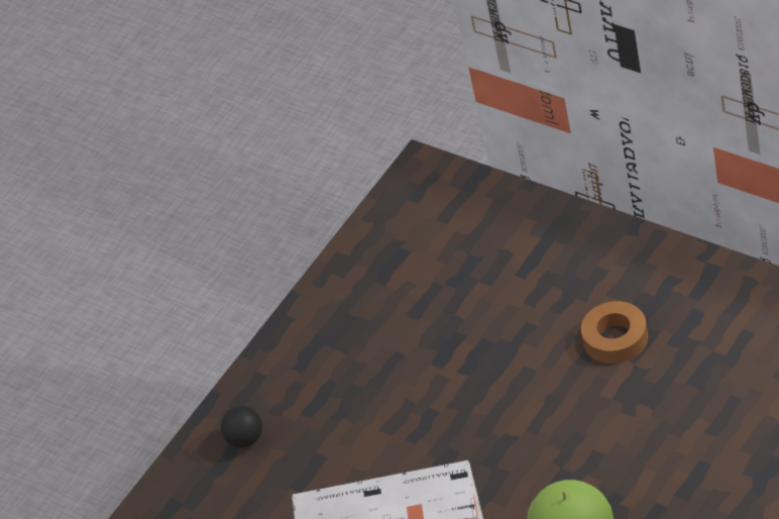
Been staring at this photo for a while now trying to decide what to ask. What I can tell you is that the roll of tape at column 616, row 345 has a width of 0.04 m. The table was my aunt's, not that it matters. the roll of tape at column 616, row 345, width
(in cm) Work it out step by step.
Physical size ≈ 4.0 cm (your figure)
So the width is 4.0 cm.
